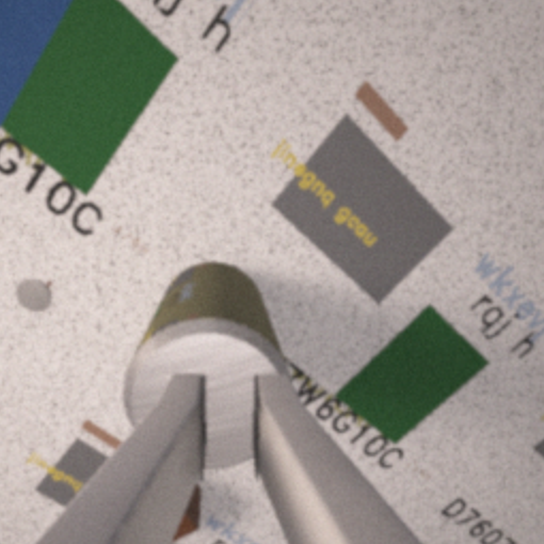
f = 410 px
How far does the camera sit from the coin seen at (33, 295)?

0.246 m

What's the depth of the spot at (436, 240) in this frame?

0.276 m

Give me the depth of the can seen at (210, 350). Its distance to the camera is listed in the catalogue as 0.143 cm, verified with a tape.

About 0.143 m, going by the photo. Is 0.143 cm a typo?

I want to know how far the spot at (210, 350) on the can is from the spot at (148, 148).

0.147 m

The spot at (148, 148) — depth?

0.244 m

